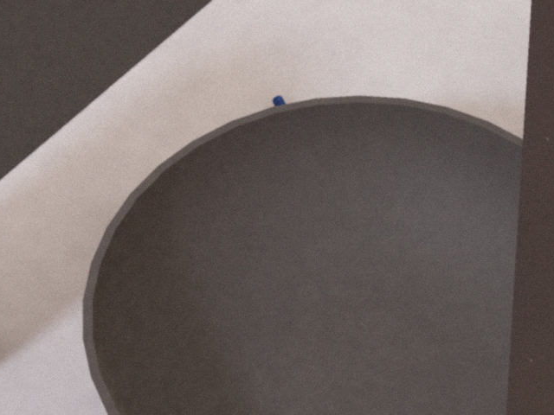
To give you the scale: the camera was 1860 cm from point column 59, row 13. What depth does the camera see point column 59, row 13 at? About 1860 millimetres, going by the photo. Is 1860 cm a typo?
